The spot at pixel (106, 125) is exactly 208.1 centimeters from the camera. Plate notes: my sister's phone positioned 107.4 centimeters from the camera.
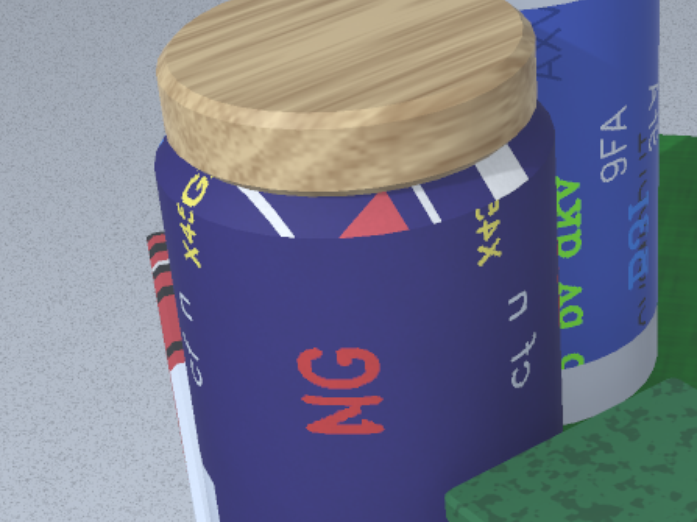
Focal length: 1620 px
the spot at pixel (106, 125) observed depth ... 208.1 centimeters
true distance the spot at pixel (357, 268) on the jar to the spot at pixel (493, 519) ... 5 centimeters
